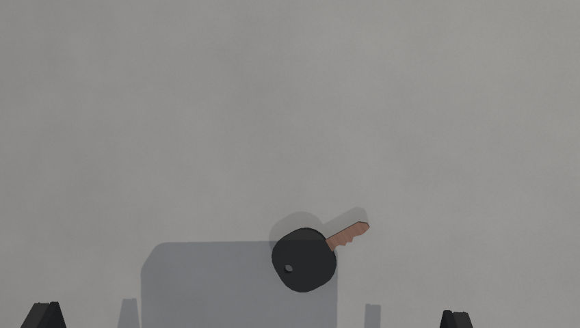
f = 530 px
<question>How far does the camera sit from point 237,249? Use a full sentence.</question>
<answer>The z-distance from the camera to point 237,249 is 24.6cm.</answer>
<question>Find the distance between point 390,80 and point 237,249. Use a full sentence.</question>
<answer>Taking depth into account, point 390,80 and point 237,249 are 10.3cm apart.</answer>
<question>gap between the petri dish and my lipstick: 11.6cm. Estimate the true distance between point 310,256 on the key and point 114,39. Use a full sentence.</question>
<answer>The vector from point 310,256 on the key to point 114,39 has a length of 13.6cm.</answer>
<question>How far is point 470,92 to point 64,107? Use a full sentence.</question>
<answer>In the real scene, point 470,92 and point 64,107 are separated by 18.8cm, point to point.</answer>
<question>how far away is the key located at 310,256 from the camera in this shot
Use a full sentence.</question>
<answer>The camera is separated from the key located at 310,256 by 23.5cm.</answer>
